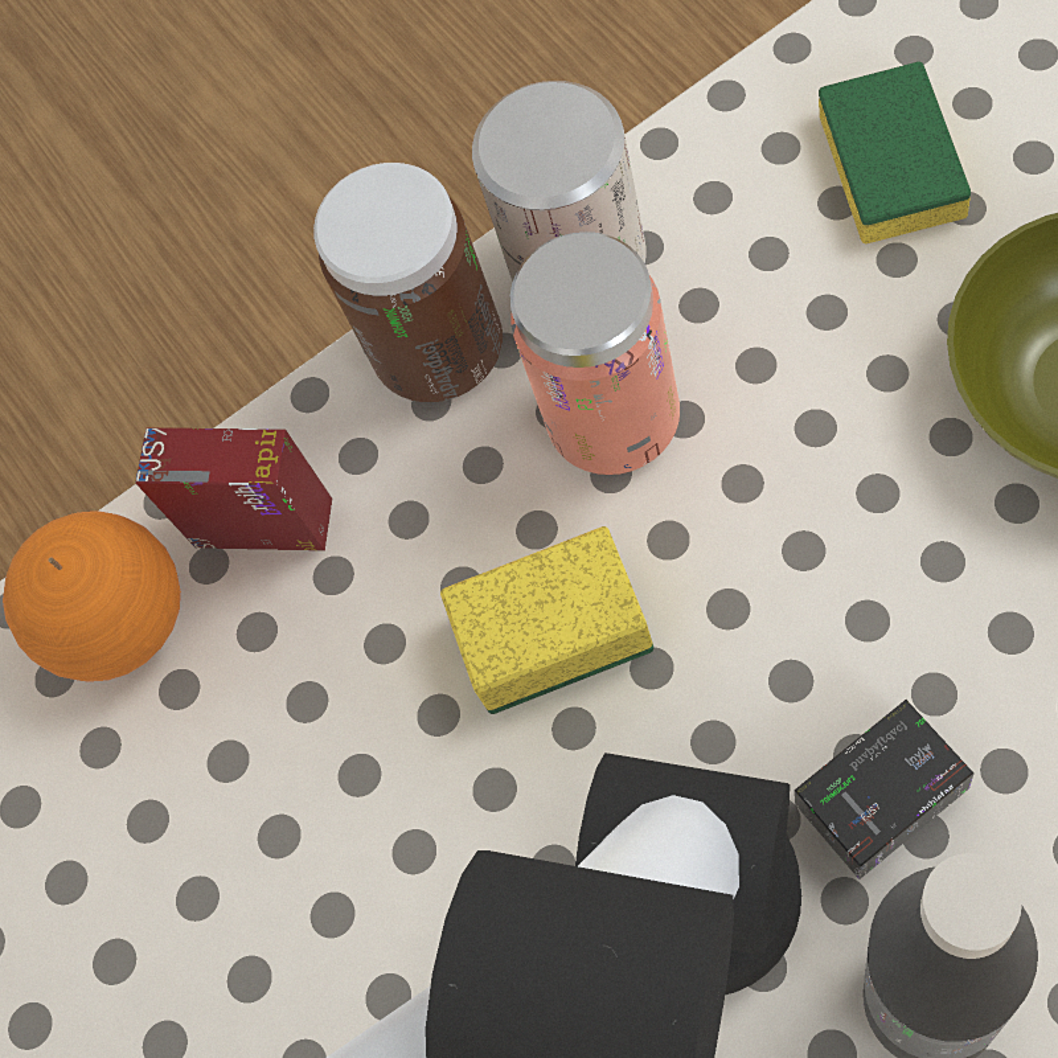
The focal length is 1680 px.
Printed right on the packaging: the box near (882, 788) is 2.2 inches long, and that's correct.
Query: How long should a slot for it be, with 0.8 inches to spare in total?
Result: 3 inches.
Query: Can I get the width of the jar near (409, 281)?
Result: 2.2 inches.
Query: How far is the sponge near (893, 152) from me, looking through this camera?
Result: 28.1 inches.
